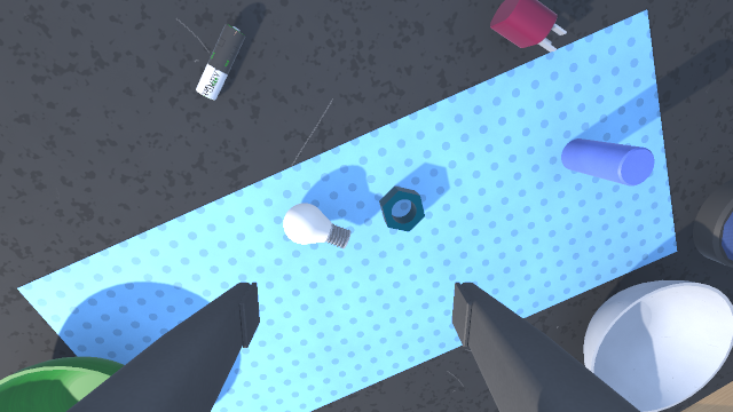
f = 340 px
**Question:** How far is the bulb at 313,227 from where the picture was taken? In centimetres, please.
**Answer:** approx. 25.7cm

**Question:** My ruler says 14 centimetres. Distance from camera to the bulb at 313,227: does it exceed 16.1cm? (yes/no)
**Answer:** no

